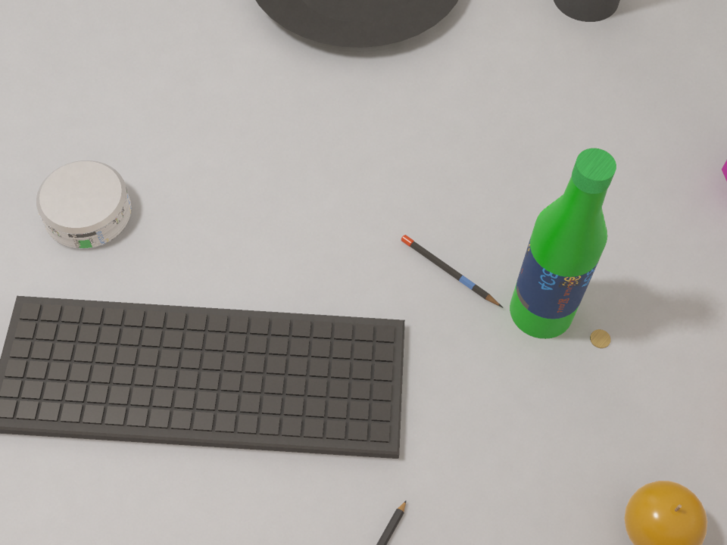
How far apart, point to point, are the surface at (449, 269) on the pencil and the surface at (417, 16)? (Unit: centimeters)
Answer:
about 32.2 centimeters
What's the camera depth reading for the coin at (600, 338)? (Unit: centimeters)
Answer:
about 93.7 centimeters
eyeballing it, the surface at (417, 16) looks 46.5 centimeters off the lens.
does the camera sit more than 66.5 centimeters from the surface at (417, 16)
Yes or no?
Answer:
yes
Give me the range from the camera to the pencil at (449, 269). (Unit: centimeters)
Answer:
about 96.4 centimeters
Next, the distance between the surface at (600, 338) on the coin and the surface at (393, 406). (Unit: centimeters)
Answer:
about 20.7 centimeters
